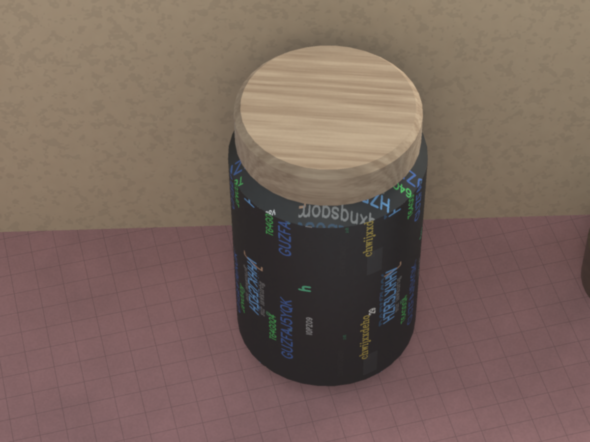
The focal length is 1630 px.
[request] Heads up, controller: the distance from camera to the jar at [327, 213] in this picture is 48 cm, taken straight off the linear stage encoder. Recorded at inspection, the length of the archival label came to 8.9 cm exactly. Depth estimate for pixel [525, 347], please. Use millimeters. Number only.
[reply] 558
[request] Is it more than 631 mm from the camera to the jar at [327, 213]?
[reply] Nope.
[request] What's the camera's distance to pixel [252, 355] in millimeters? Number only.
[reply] 549
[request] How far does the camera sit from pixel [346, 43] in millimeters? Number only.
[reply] 530
